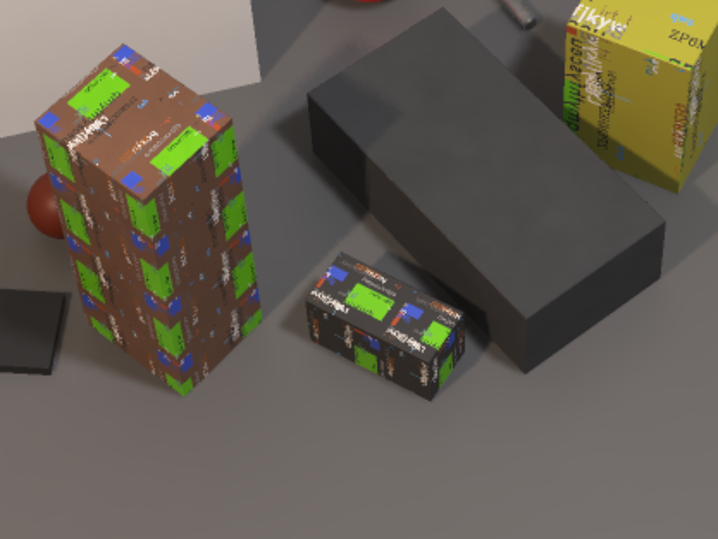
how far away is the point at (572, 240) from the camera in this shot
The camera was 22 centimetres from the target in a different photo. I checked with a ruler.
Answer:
140 centimetres.
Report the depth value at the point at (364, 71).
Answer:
147 centimetres.
